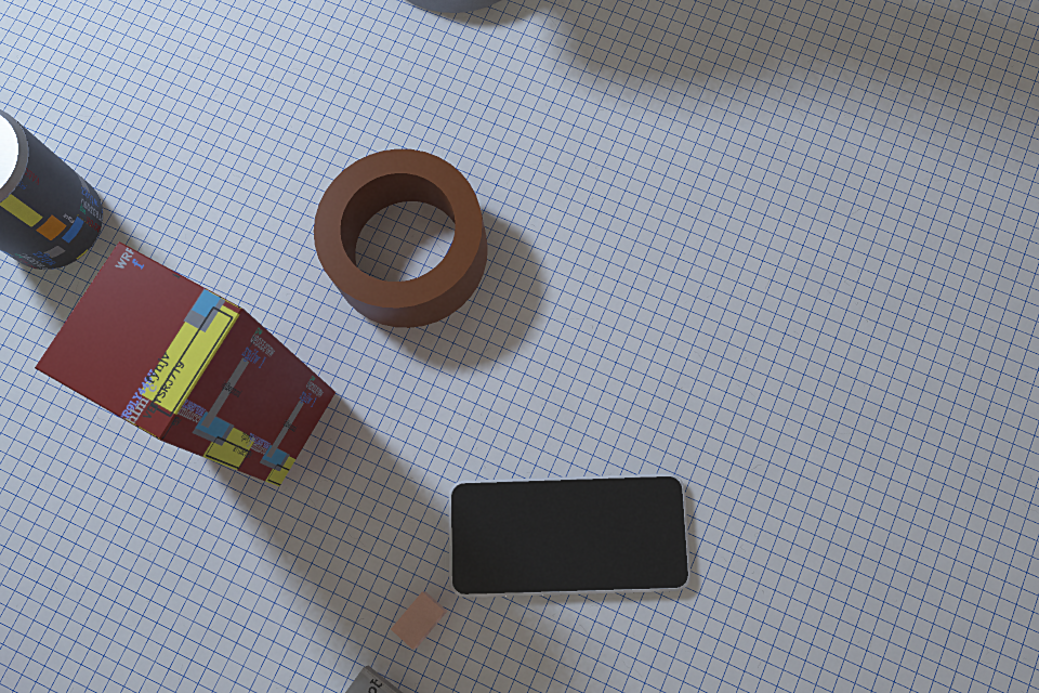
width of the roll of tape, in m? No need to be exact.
~0.11 m

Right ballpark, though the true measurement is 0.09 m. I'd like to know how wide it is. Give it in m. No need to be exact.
0.09 m

